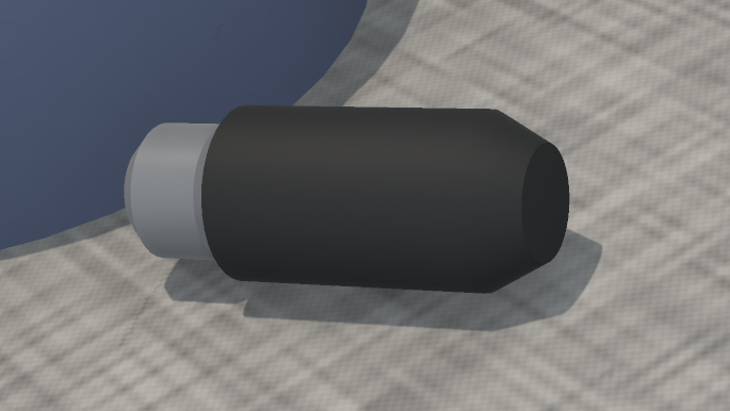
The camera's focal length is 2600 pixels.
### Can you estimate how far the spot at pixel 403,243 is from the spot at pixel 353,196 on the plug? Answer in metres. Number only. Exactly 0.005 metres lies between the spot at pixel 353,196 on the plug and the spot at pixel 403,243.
0.005

